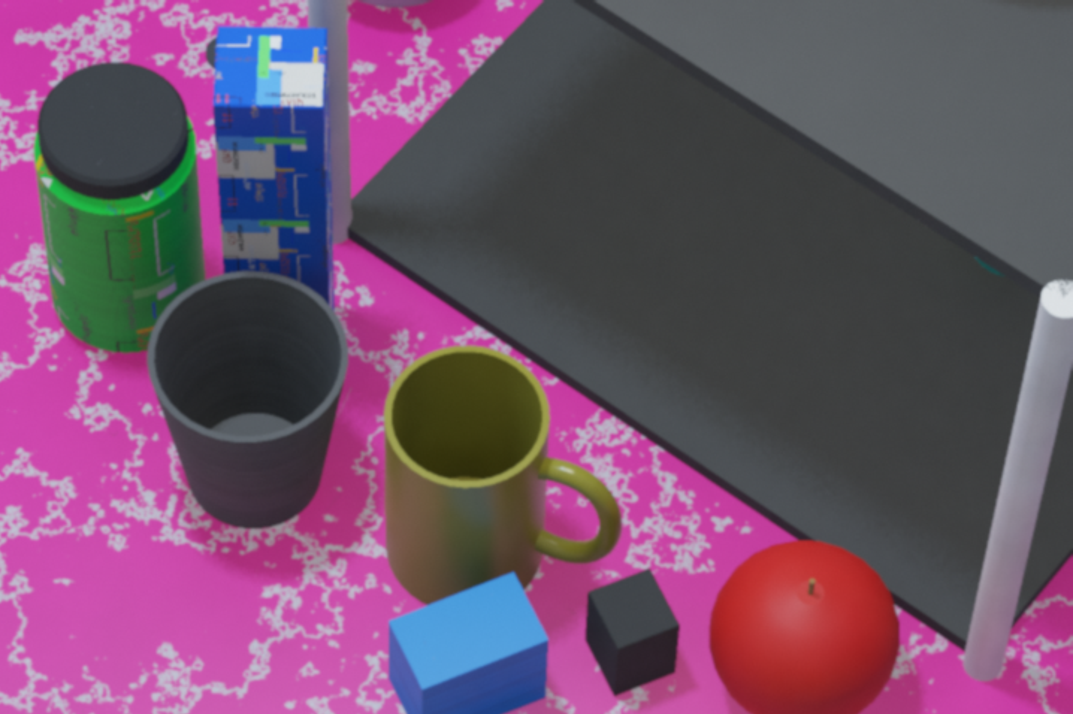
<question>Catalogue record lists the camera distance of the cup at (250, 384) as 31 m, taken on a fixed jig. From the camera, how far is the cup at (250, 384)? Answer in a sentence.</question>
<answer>I think there's been a mix-up: it looks like 2.05 m, not 31 m.</answer>
